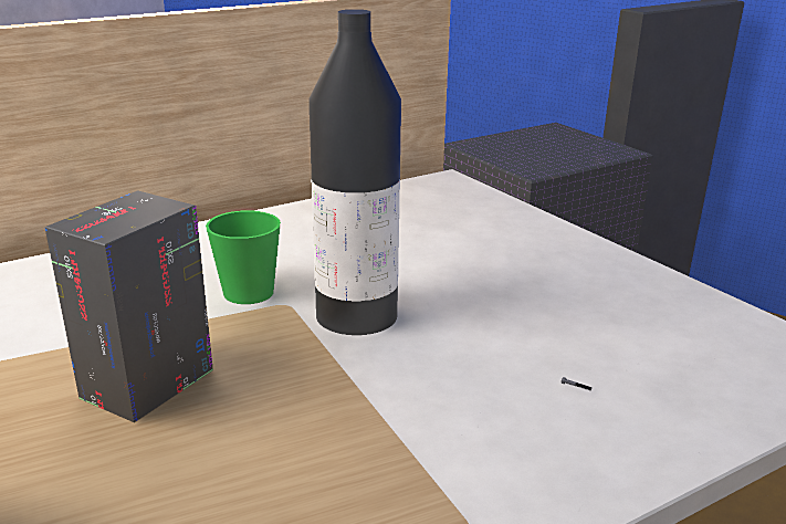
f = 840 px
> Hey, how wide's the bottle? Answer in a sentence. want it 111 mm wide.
It measures about 84 mm.
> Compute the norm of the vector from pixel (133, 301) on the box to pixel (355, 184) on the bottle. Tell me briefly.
Around 236 mm.
